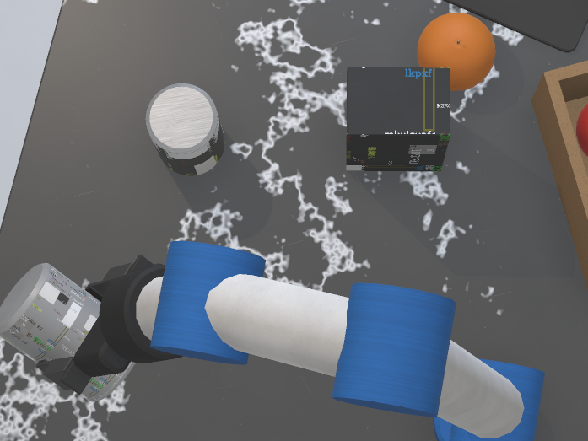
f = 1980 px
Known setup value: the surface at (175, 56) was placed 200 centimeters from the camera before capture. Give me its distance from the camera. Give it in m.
2

